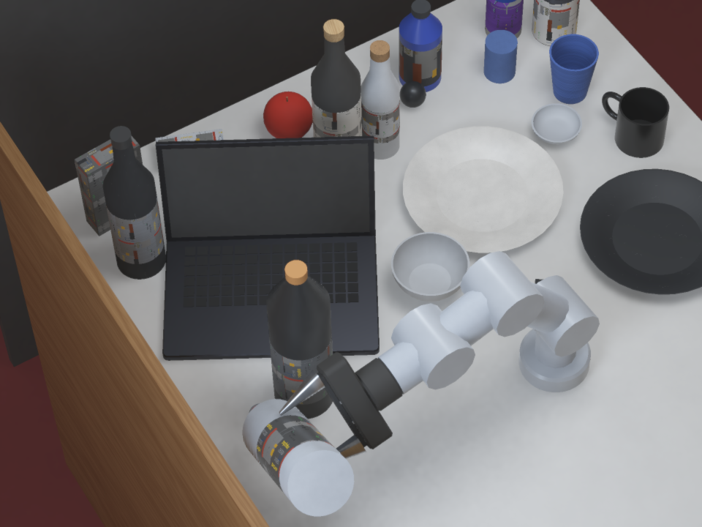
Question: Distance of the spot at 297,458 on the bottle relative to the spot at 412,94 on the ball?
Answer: 89 cm

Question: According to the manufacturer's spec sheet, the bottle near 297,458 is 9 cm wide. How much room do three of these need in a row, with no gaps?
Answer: 27 cm

